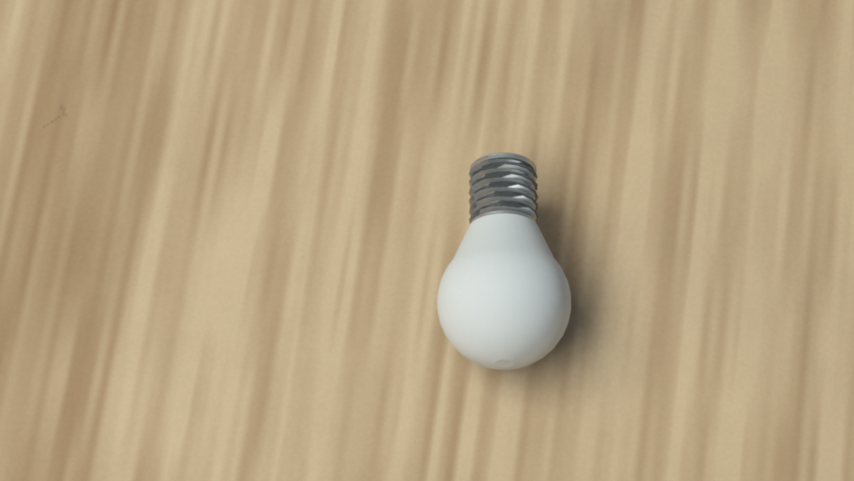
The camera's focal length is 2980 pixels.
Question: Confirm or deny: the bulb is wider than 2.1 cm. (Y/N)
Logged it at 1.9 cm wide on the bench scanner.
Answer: N.

